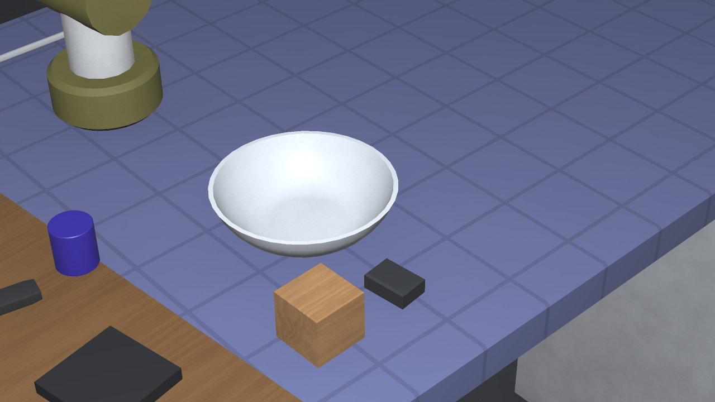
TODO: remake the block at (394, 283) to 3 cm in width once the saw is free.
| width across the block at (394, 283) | 2.2 cm |
